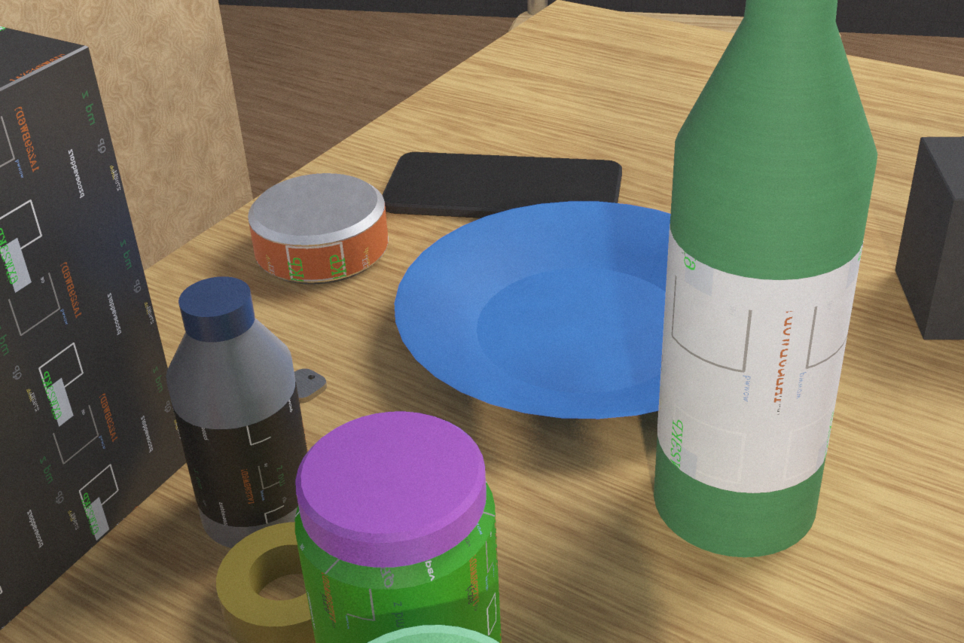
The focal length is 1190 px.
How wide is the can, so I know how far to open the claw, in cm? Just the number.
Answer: 8.3
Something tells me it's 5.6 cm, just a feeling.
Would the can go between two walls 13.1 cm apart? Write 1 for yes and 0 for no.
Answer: 1
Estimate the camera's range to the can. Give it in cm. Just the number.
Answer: 71.4
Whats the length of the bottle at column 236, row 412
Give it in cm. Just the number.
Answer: 11.8
